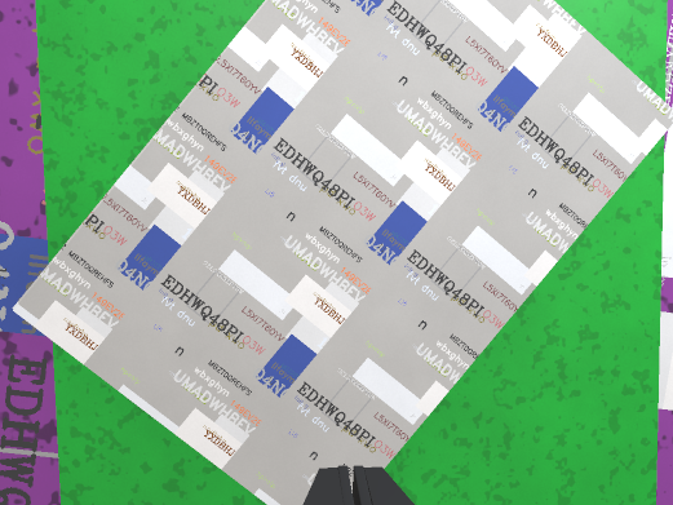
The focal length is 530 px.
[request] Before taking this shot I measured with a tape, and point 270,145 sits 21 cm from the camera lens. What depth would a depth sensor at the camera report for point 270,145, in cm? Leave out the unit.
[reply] 21
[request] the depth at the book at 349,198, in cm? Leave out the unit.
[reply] 21.7
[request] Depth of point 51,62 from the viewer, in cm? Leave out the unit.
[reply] 22.1
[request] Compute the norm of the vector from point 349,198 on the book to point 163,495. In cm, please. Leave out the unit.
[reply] 16.4
